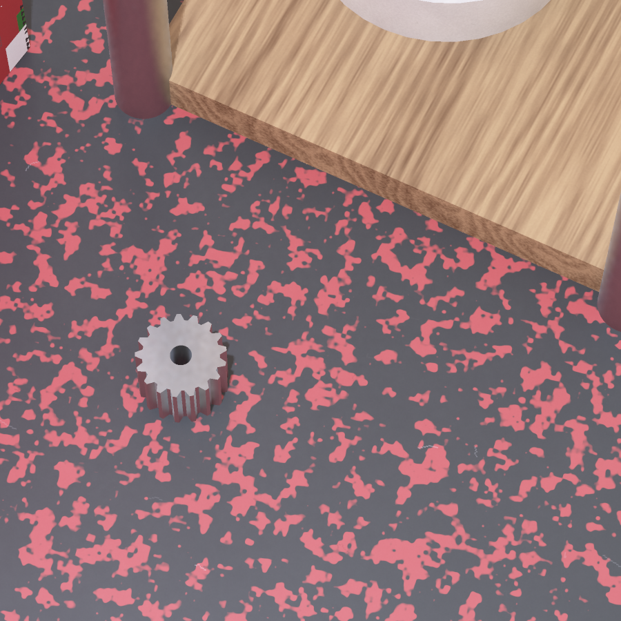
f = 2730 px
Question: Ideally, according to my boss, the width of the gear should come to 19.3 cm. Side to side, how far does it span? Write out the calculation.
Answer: Depth ≈ 86.3 cm
Edge pixels: (137, 370), (227, 365)
Span in pixels = √((227 − 137)² + (370 − 365)²) = 90 px
Actual span = depth × span in pixels / focal length = 86.3 × 90 / 2730 = 2.8 cm
